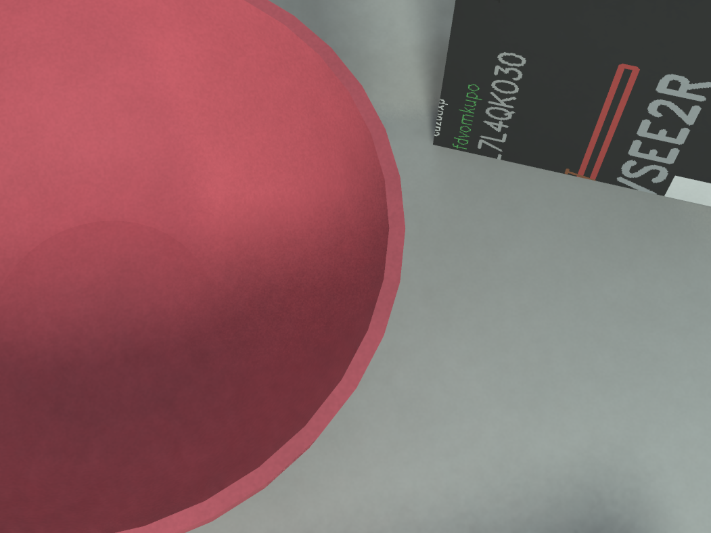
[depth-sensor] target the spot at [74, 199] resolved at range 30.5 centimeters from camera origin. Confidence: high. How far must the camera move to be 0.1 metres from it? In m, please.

0.205 metres

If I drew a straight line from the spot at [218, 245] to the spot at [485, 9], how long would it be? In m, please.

0.09 metres

